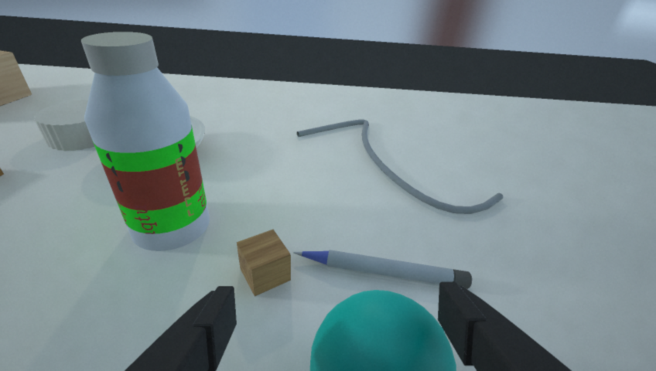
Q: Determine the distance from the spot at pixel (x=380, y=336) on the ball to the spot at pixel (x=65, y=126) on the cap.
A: 12.5 inches.
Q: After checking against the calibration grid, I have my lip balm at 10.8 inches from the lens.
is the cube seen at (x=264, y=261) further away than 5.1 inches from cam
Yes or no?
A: Yes.
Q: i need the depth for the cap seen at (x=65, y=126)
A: 11.3 inches.
